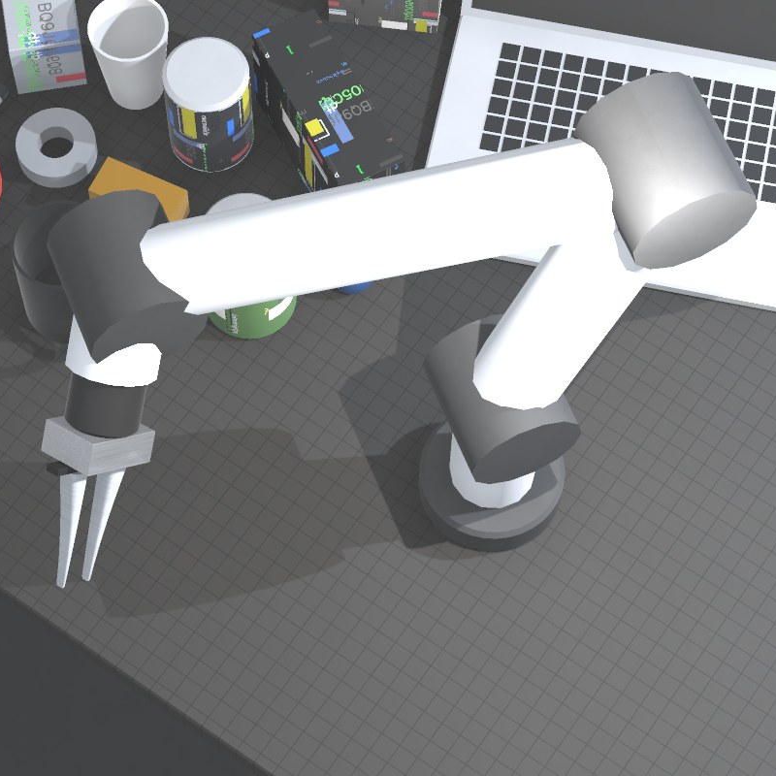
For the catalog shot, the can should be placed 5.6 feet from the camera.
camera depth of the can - 7.1 feet
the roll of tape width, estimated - 0.2 feet
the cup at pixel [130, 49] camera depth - 7.5 feet
